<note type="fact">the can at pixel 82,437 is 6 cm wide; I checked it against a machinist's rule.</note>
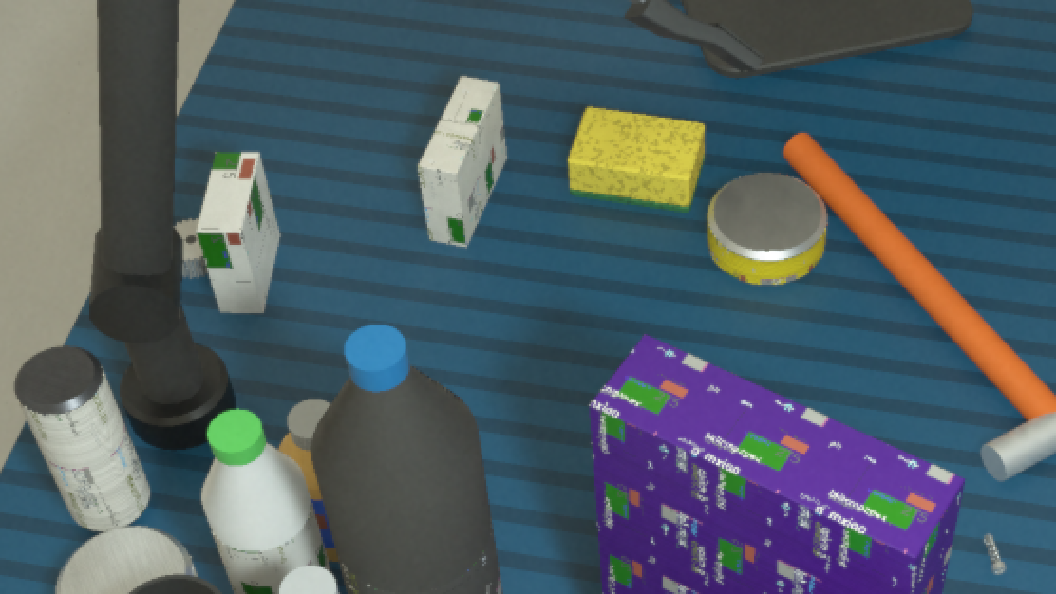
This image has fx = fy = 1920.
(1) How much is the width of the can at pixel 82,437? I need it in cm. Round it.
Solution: 6 cm
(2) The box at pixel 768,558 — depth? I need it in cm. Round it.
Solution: Depth: 114 cm.
